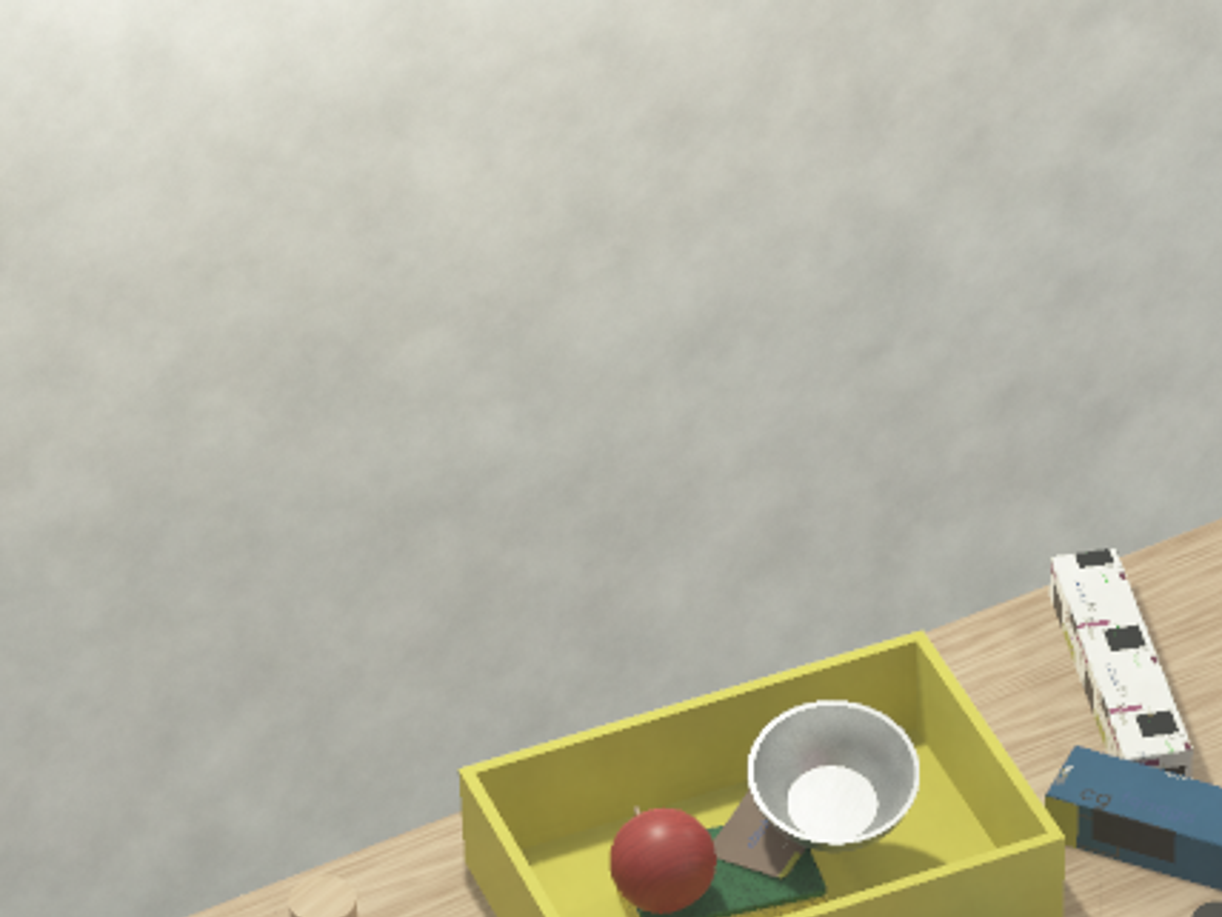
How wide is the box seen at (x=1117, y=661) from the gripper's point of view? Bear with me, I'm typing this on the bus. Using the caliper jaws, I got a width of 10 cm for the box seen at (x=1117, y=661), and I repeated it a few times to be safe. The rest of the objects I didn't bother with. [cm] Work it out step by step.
Actual size = 10.0 cm (your figure)
So the width is 10.0 cm.
